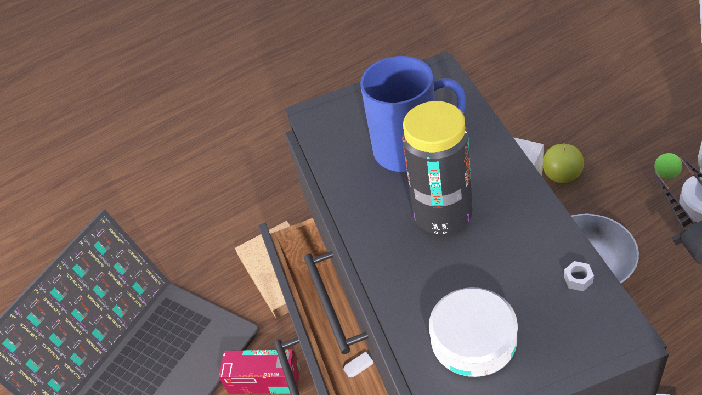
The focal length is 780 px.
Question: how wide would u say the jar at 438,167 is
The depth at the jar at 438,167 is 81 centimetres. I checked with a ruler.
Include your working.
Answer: Depth ~ 81.0 cm (from the question)
Edge pixels: (407, 171), (469, 163)
Size in pixels = sqrt((469 - 407)**2 + (171 - 163)**2) = 63 px
Physical size = depth * size in pixels / focal length = 81.0 * 63 / 780 = 6.5 cm
